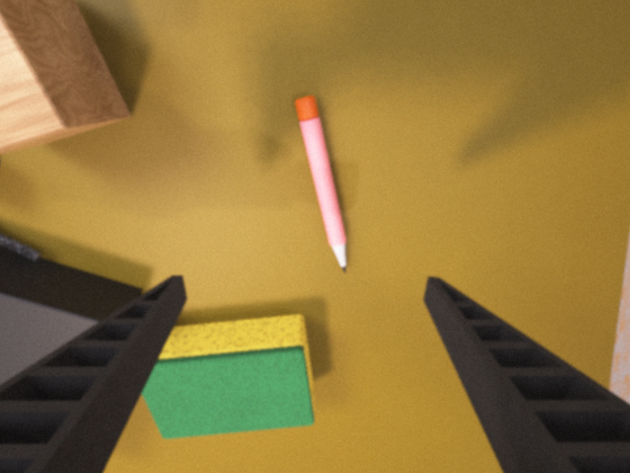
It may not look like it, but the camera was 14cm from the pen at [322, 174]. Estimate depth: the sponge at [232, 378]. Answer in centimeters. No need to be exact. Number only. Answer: 16
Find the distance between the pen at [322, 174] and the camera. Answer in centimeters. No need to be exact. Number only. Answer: 14
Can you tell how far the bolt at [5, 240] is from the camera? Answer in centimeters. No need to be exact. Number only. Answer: 15
